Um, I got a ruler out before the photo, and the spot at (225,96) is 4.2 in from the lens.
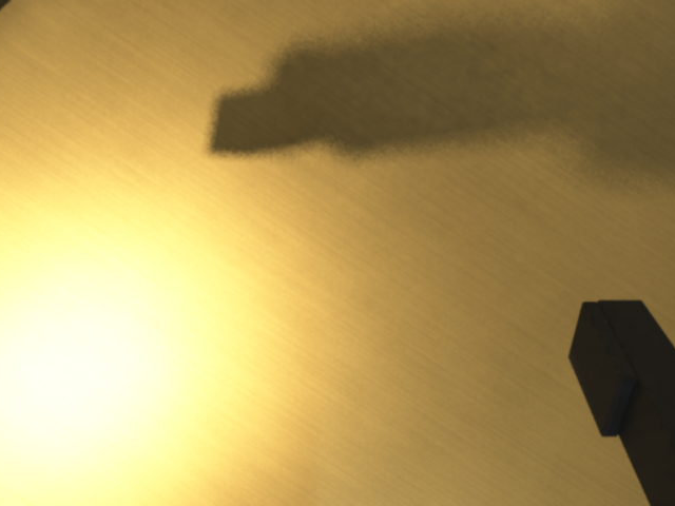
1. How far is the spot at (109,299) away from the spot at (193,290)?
0.6 in
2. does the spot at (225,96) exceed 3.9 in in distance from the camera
Yes
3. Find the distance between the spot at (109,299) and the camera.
4.6 in
